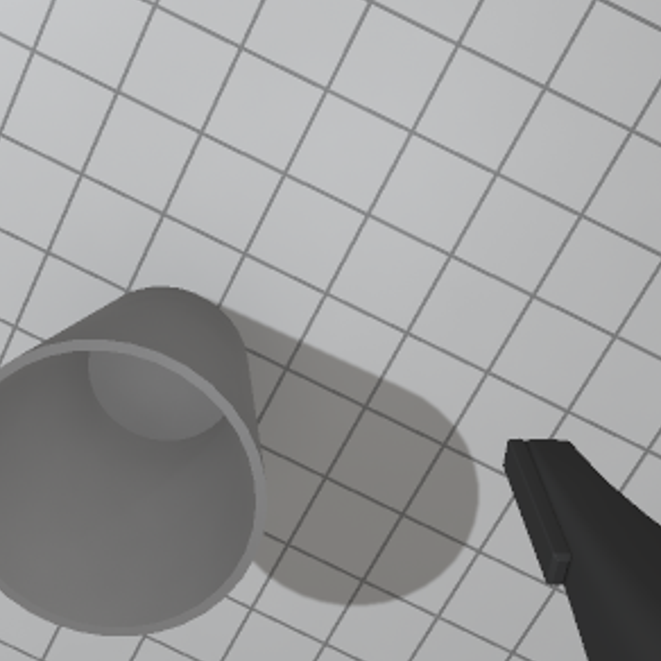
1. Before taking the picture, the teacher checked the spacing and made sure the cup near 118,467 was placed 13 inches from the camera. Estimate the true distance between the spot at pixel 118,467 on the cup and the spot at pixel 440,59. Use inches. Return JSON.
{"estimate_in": 7.6}
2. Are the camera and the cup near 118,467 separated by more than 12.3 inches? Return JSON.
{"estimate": true}
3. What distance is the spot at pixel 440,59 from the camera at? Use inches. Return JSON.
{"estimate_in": 11.9}
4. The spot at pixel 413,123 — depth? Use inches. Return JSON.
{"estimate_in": 12.2}
